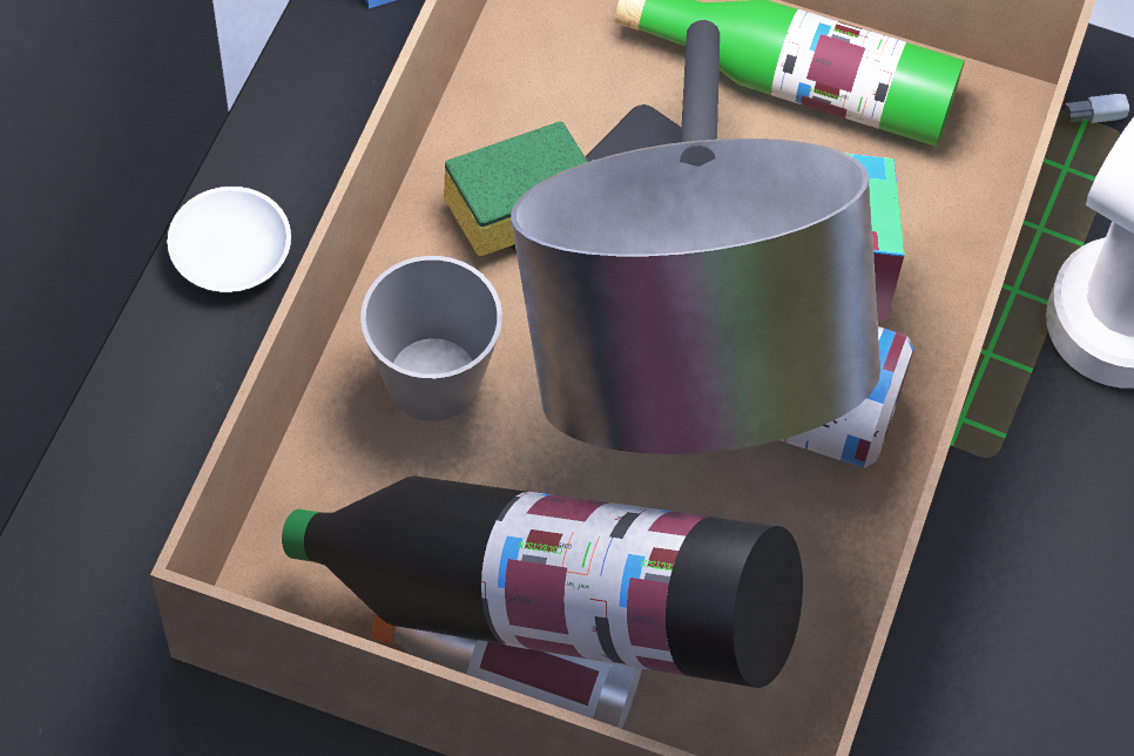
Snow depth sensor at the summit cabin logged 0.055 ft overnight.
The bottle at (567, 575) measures 0.3 ft across.
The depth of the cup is 5.7 ft.
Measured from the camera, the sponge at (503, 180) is 5.7 ft away.
